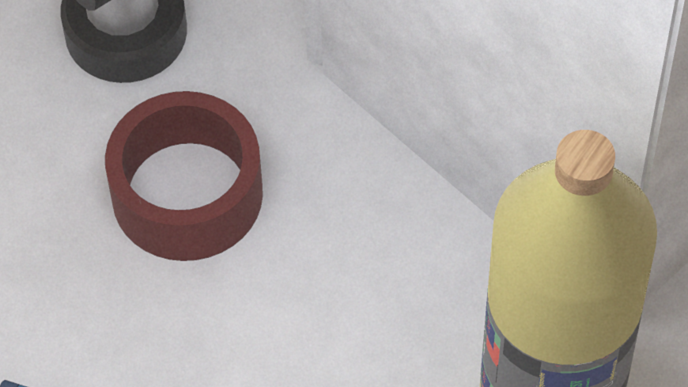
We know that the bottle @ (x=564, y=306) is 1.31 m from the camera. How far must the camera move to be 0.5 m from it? 0.81 m.
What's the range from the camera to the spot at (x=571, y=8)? 1.32 m.
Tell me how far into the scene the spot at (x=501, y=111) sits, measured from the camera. 1.47 m.
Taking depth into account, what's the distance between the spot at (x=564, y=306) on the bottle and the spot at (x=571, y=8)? 0.16 m.
